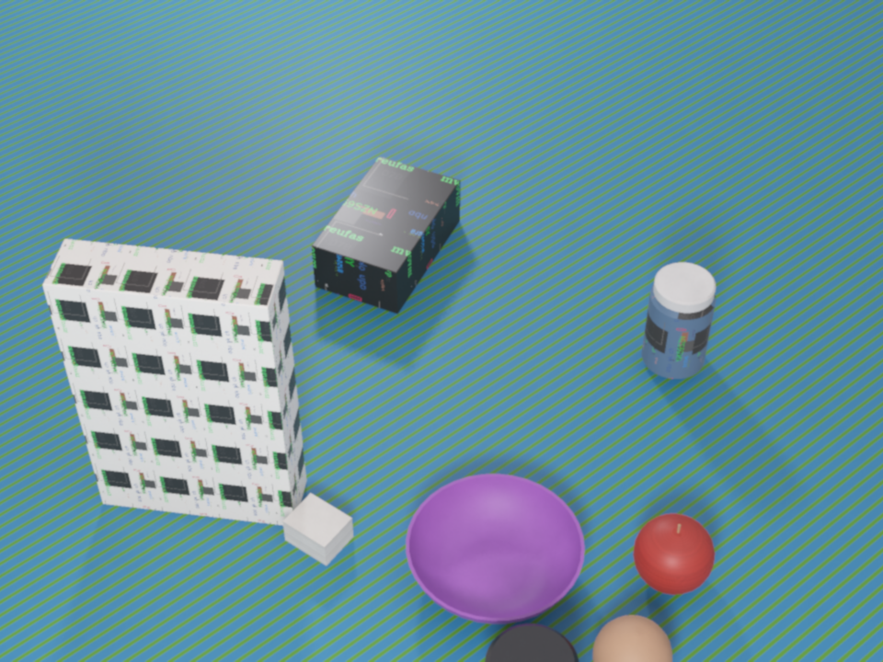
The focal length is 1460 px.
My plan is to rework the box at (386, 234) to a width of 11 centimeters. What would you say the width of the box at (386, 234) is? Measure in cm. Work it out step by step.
Distance: about 158.3 cm
Opposite edges: (343, 204), (431, 262)
Size in the image = sqrt((431 - 343)^2 + (262 - 204)^2) = 105 px
Actual size = distance * size in the image / focal length = 158.3 * 105 / 1460 = 11.4 cm
